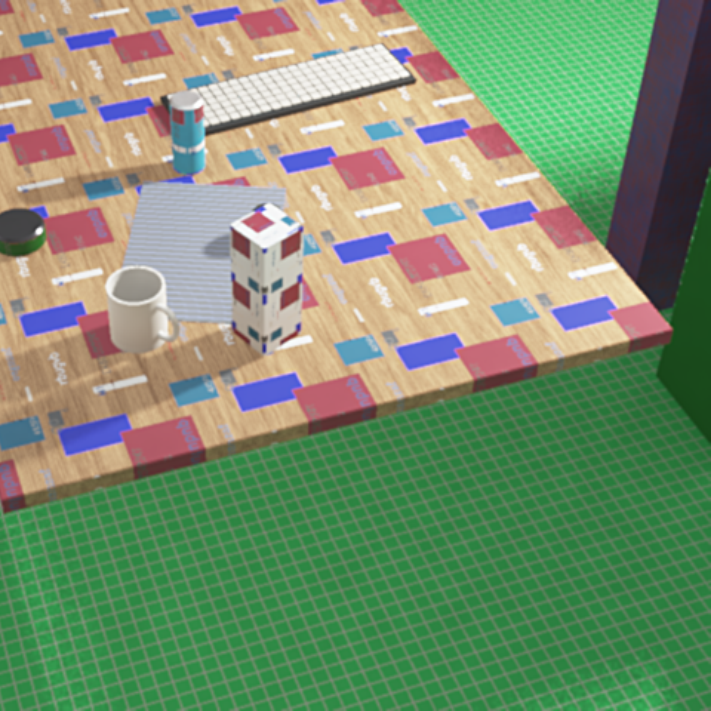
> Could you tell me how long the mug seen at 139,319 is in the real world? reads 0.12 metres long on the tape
The span of the mug seen at 139,319 along its longest direction is 0.12 metres.
